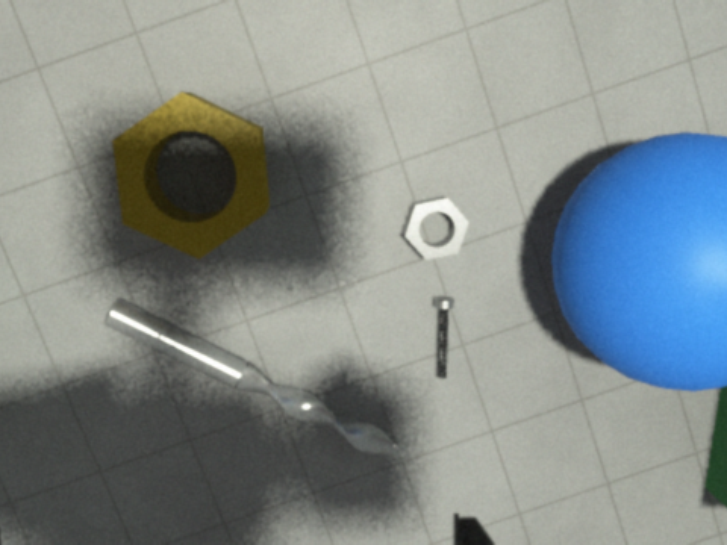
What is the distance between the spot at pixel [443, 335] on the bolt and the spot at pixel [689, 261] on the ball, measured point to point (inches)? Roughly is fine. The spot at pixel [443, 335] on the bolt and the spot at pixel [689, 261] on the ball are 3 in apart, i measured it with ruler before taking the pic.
3 in
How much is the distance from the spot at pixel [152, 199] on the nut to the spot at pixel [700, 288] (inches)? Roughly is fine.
about 5 in
